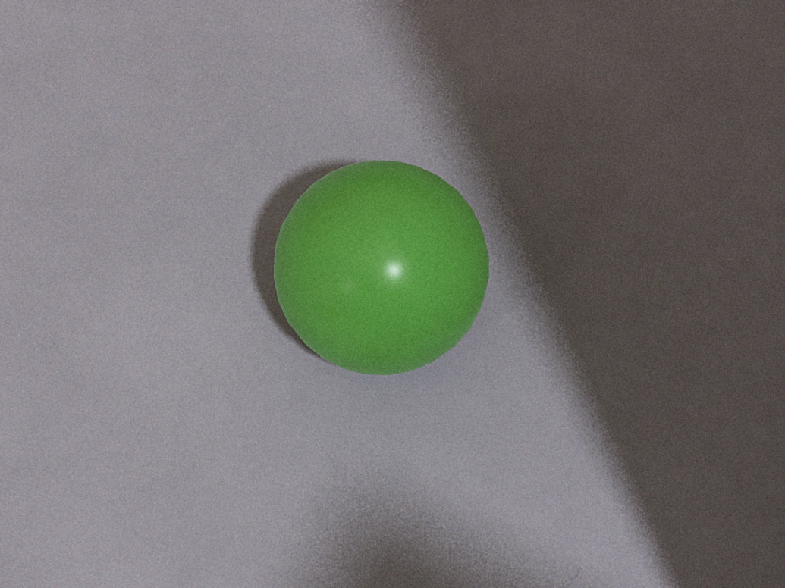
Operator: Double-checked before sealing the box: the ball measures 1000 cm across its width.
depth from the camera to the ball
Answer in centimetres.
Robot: About 29.4 cm.
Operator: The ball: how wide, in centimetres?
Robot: About 3.9 cm, going by the photo. Is 1000 cm a typo?
